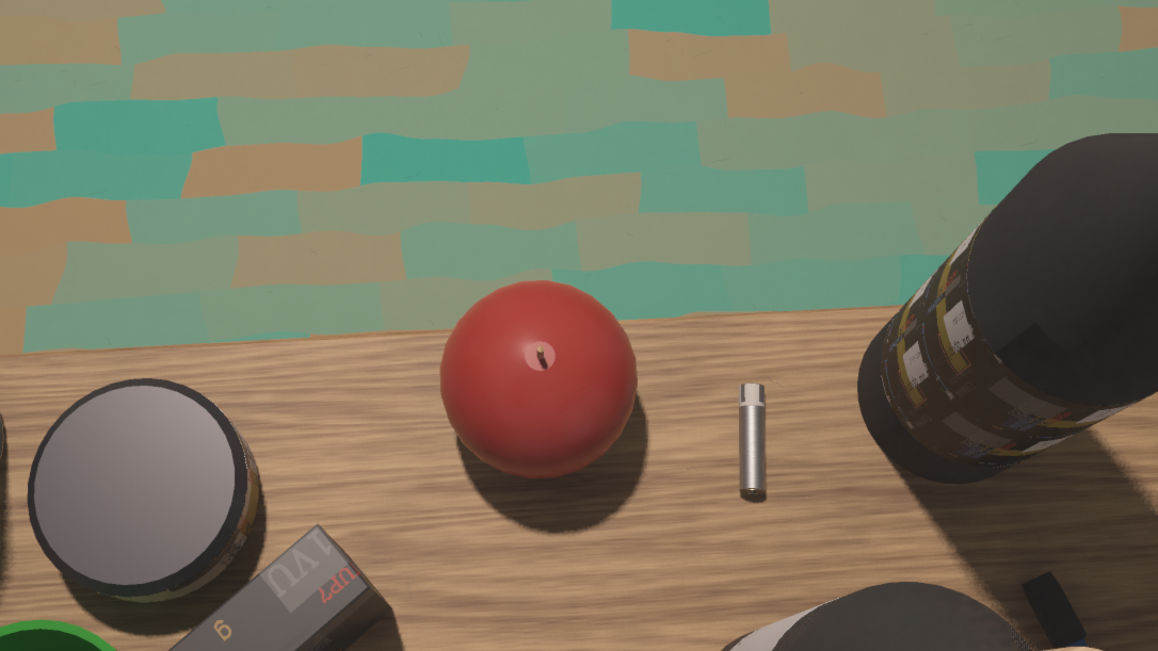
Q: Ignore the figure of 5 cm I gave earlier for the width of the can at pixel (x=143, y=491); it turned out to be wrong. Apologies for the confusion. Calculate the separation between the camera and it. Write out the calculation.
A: Real size ≈ 8.7 cm
Edges: (43, 440), (244, 541)
Apparent size = √((244 − 43)² + (541 − 440)²) = 225 px
Focal length ≈ 1410 px
Distance from the camera = focal length × real size ÷ apparent size = 1410 × 8.7 ÷ 225 = 54.5 cm
